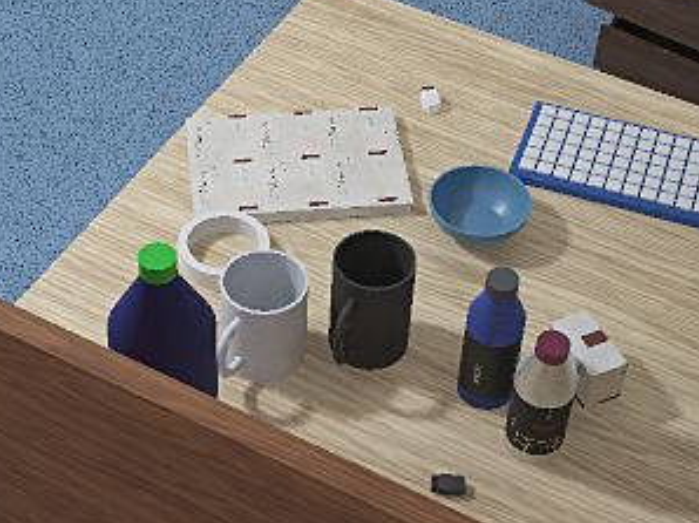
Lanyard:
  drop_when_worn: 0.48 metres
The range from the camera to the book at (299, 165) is 1.7 metres.
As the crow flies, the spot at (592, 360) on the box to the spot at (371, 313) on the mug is 0.21 metres.
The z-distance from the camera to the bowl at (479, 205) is 1.68 metres.
